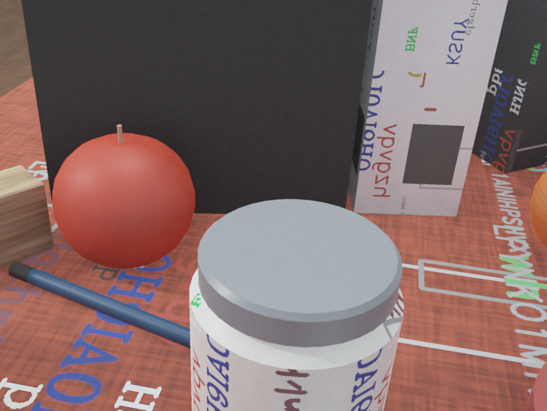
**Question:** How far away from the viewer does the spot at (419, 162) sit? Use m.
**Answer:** 0.425

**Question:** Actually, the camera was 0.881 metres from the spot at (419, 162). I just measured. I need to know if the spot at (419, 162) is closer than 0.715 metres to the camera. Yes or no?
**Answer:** No.

